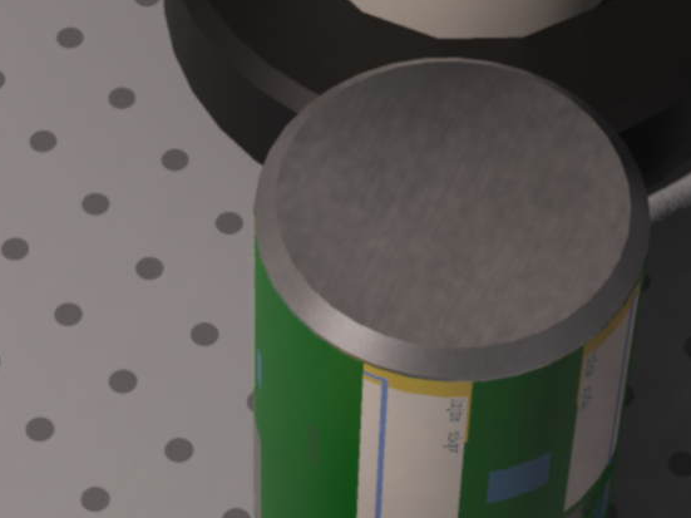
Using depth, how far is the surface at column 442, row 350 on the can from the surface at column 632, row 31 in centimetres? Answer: 16 centimetres.
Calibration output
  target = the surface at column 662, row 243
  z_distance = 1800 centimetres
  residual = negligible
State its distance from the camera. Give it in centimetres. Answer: 1800 centimetres can't be right. It looks like about 81.8 centimetres.
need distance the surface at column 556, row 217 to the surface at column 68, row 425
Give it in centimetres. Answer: 14.8 centimetres.
